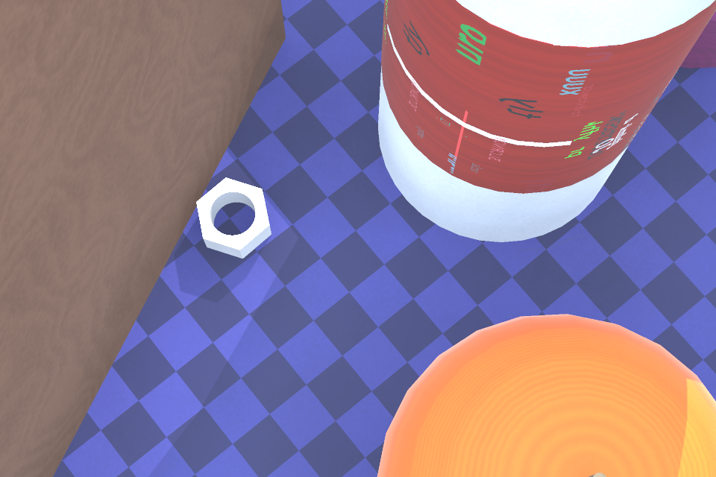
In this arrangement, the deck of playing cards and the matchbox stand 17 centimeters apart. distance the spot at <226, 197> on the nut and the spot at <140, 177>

About 5 centimeters

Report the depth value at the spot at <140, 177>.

About 25 centimeters

